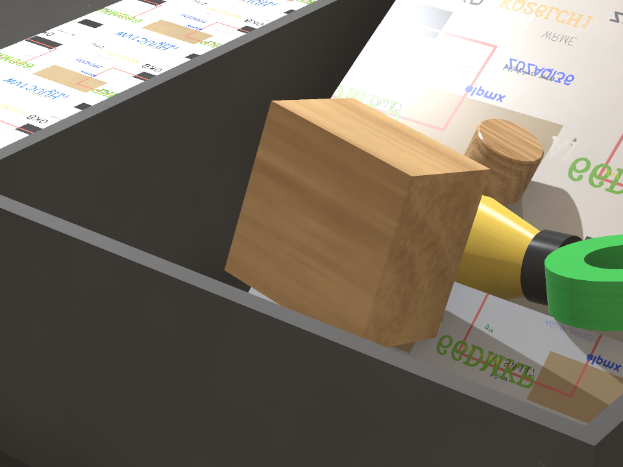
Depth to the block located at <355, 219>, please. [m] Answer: 0.651m.
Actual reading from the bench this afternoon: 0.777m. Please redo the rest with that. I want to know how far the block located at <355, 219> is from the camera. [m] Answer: 0.777m.
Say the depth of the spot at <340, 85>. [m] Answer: 1.029m.
